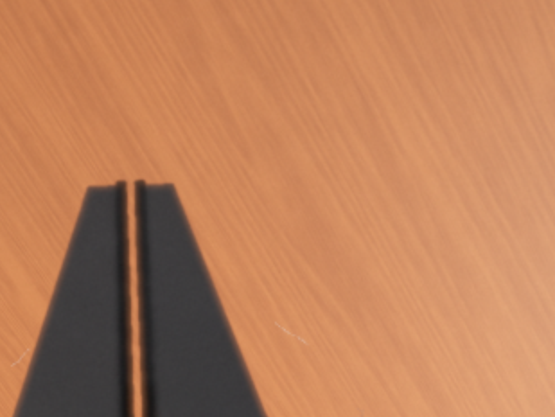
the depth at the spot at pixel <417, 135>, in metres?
~0.24 m
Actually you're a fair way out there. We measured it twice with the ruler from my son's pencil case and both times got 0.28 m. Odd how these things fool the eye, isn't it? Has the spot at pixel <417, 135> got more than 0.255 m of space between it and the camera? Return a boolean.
True
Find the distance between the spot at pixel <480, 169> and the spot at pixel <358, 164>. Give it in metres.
~0.035 m
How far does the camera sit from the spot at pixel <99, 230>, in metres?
~0.13 m
